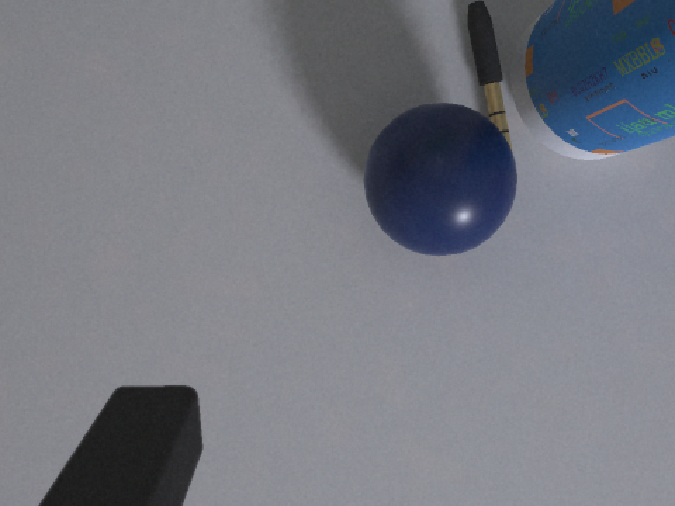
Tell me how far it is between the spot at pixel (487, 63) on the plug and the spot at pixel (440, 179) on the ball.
7 centimetres
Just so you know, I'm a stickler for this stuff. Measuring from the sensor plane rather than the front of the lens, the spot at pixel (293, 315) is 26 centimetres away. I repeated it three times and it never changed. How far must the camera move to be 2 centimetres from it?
24 centimetres
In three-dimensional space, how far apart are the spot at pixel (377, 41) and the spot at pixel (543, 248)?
10 centimetres
